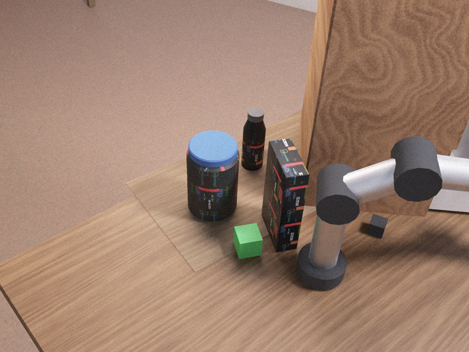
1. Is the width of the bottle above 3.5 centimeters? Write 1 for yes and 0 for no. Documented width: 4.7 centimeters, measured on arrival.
1
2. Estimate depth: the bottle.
115.9 centimeters
